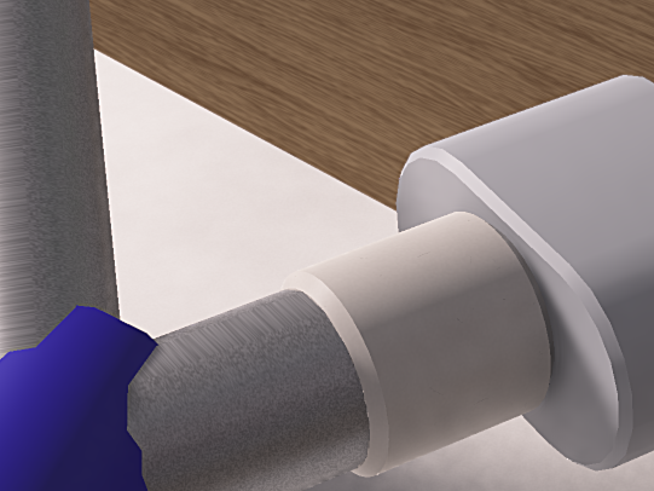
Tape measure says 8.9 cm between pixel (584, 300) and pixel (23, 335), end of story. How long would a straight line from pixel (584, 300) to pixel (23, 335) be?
8.9 cm

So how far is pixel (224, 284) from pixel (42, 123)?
23.5 cm

